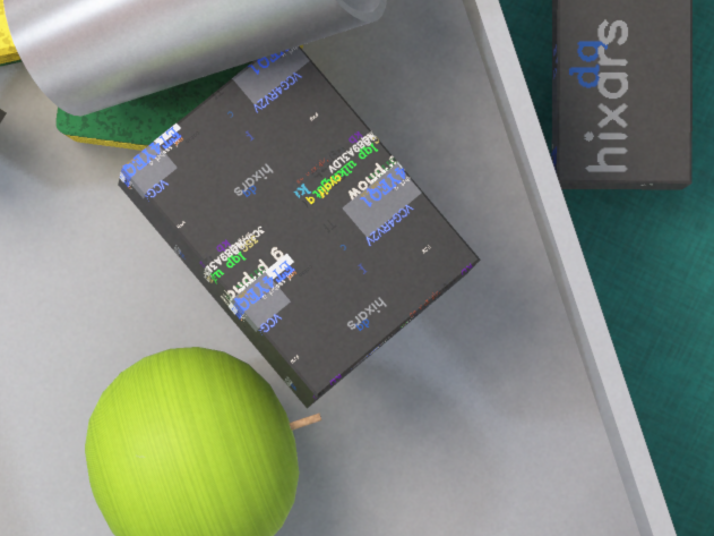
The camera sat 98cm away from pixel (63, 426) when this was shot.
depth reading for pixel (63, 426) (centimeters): 98
